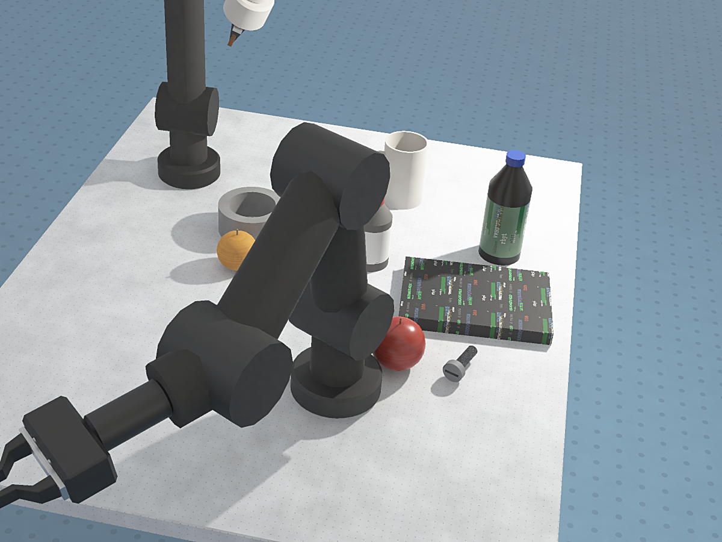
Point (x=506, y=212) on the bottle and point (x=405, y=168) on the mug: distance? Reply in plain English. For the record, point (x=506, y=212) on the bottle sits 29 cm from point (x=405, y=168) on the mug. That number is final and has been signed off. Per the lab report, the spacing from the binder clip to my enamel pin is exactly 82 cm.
I get 29 cm.
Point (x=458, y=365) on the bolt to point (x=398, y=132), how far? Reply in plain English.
Straight line: 70.3 cm.
